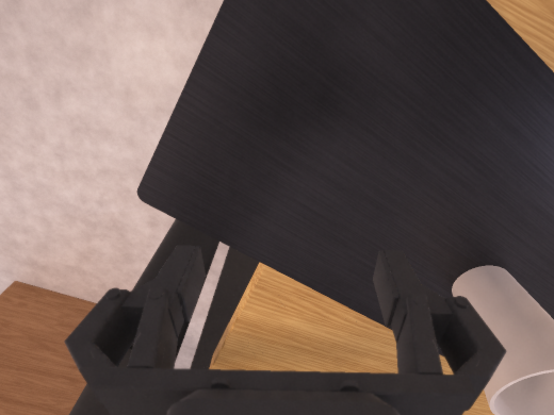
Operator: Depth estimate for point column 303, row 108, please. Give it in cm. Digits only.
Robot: 21.9
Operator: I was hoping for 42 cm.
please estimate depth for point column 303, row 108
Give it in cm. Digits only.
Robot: 21.9
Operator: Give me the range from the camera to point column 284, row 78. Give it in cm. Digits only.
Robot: 20.9
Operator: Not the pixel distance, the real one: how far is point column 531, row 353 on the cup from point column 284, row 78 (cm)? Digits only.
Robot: 24.8
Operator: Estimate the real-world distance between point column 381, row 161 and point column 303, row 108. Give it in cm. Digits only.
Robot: 7.1
